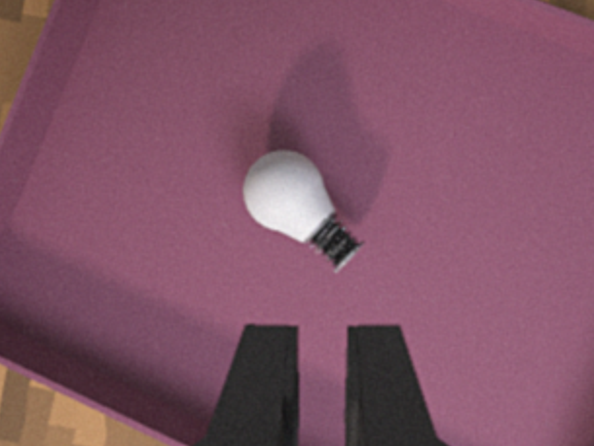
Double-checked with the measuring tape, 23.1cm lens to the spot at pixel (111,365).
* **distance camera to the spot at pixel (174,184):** 22.5cm.
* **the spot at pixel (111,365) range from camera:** 23.1cm.
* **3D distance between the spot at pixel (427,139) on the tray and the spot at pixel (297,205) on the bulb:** 6.2cm.
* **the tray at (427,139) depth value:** 20.8cm.
